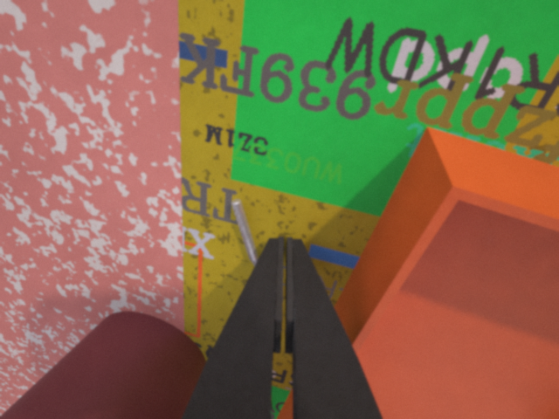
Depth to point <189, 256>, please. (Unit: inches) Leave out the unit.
5
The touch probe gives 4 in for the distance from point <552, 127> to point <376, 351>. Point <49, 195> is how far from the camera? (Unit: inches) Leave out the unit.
5
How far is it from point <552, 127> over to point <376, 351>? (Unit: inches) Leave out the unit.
4
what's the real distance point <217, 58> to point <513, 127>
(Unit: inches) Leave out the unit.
3
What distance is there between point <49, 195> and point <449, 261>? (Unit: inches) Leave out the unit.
6
